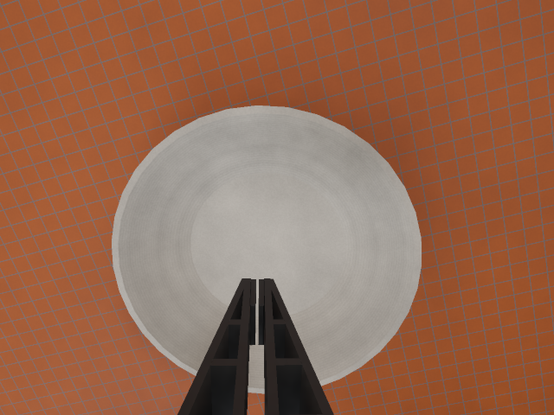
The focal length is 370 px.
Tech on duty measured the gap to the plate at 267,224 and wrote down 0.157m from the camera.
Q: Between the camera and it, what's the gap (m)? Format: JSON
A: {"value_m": 0.157}
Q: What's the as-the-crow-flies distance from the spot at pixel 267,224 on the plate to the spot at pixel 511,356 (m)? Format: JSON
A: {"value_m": 0.129}
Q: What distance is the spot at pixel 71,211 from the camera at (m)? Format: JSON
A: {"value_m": 0.163}
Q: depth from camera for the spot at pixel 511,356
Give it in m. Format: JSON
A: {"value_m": 0.172}
